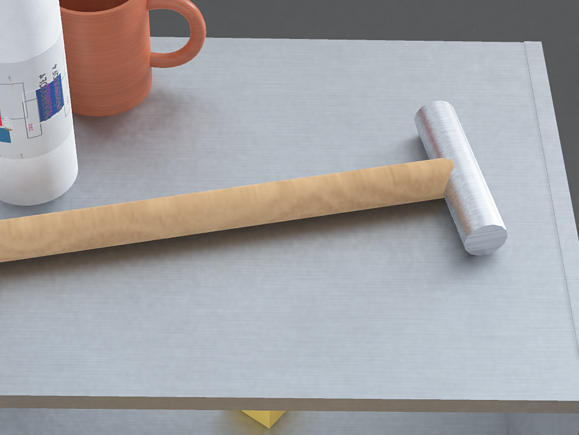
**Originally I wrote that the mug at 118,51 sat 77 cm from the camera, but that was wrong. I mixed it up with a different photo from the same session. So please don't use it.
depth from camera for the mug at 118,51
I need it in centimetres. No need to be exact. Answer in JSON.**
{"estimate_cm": 93}

